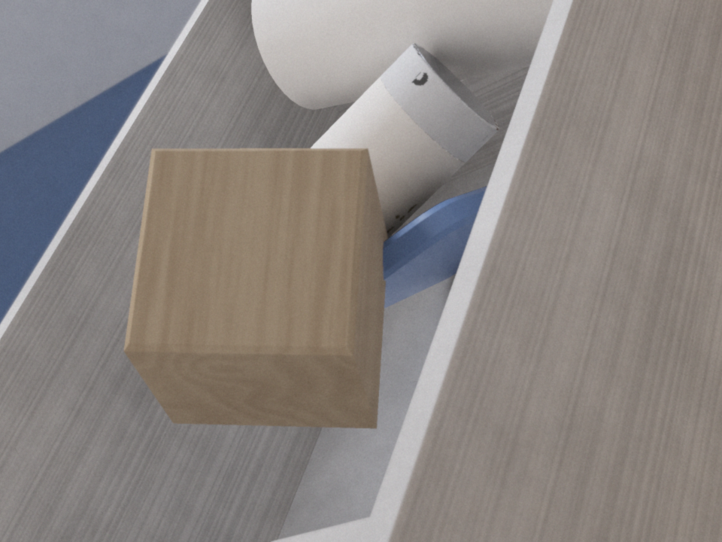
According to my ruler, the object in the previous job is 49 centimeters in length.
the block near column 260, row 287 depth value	34 centimeters
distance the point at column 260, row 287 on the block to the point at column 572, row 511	10 centimeters
